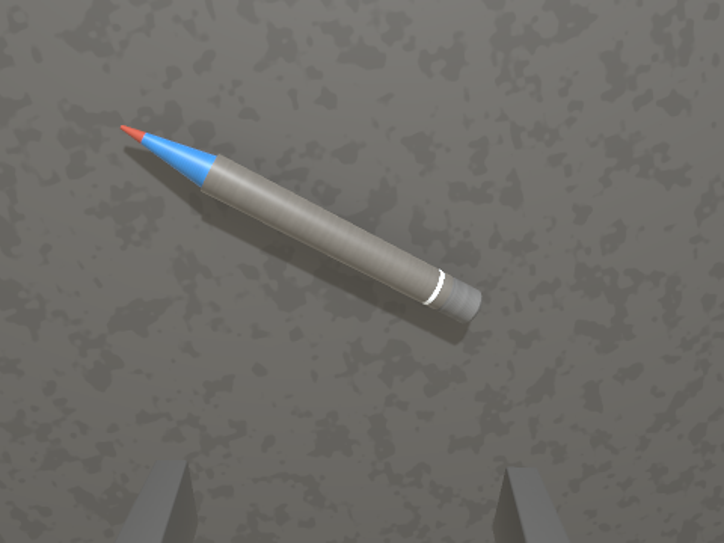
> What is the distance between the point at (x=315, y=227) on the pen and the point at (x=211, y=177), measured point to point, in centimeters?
About 2.8 cm apart.
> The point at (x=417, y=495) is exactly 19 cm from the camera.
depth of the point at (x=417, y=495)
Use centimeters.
19 cm.
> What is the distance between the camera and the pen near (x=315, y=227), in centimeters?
14.8 cm.
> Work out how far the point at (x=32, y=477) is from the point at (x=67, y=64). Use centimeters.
11.9 cm
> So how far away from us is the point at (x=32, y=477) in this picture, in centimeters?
It's 17.6 cm away.
